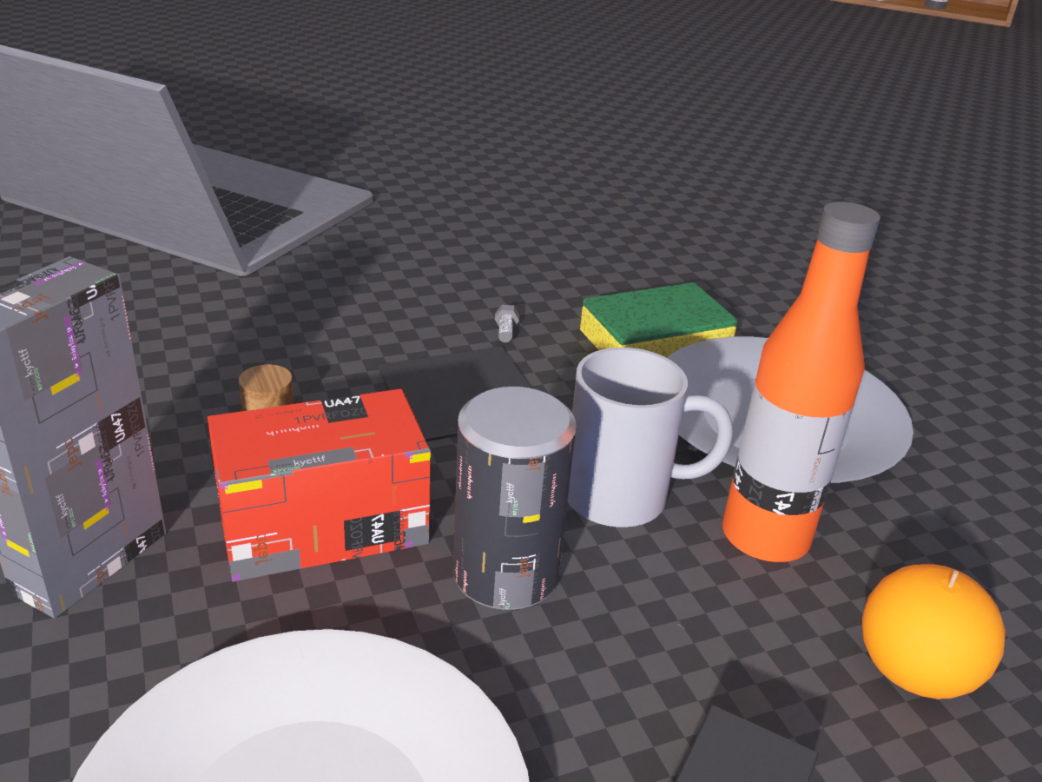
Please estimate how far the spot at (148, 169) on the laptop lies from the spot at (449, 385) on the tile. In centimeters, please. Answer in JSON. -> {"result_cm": 32.9}
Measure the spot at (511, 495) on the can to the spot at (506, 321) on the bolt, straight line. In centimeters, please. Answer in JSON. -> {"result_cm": 33.5}
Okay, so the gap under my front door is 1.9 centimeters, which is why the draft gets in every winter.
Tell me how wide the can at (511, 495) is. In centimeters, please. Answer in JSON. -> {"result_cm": 6.2}
